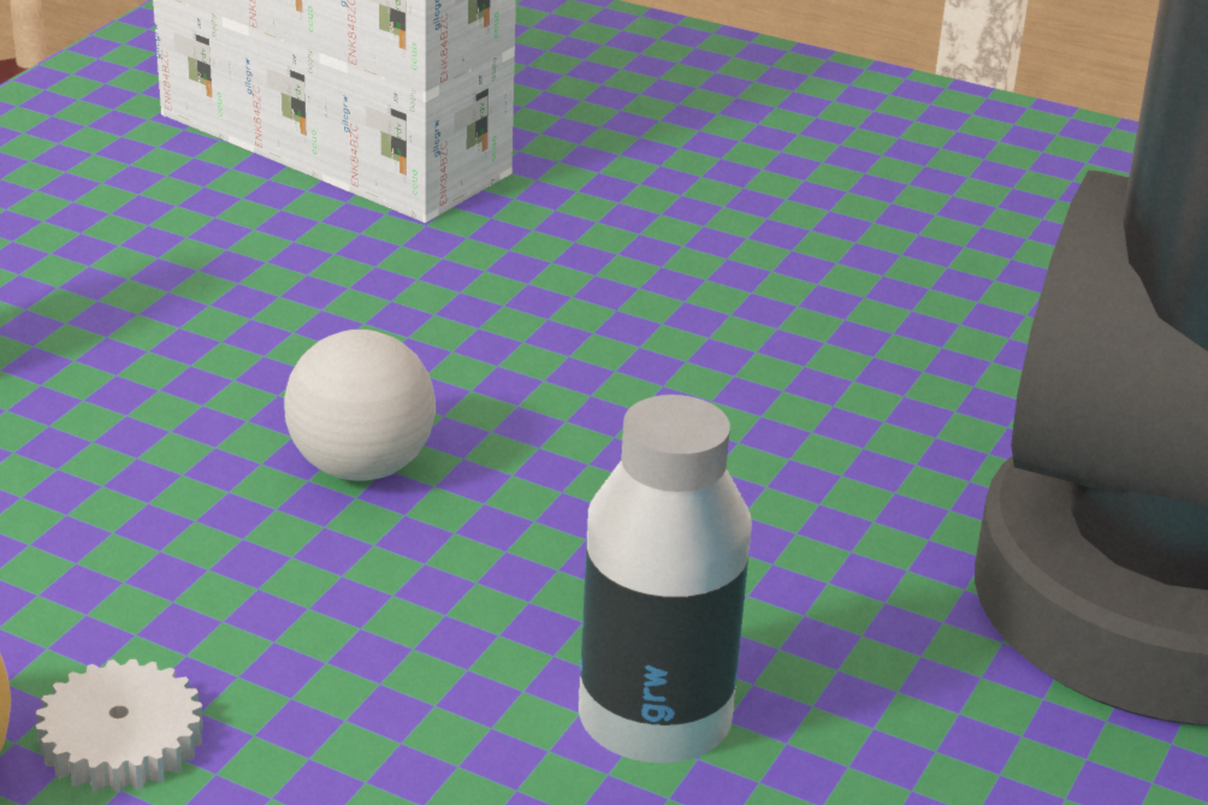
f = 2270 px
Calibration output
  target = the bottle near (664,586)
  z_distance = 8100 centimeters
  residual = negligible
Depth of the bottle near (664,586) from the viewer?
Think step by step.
8100 centimeters can't be right, so I'll go by the picture.
True size ~ 4.6 cm
Edge pixels: (585, 572), (744, 584)
Size in pixels = sqrt((744 - 585)**2 + (584 - 572)**2) = 159 px
Depth = focal length * true size / size in pixels = 2270 * 4.6 / 159 = 65.7 cm
